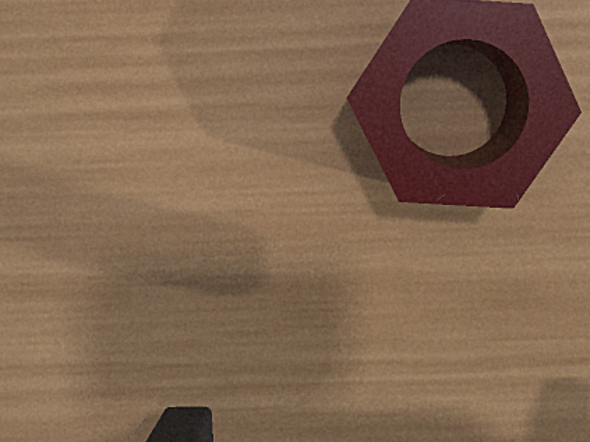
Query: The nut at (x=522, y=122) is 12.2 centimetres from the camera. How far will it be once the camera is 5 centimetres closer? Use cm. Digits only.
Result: 7.2
